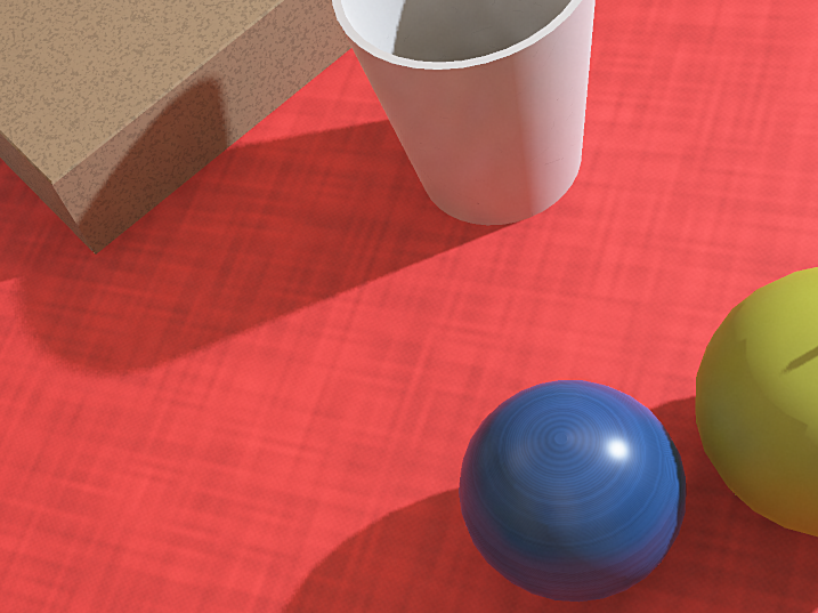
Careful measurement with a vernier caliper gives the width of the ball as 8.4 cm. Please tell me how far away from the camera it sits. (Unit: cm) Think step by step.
True size = 8.4 cm (from the question)
Edge pixels: (459, 490), (685, 490)
Size in the image = 685 − 459 = 226 px
Focal length ≈ 1420 px
Depth = focal length × true size / size in the image = 1420 × 8.4 / 226 = 52.8 cm
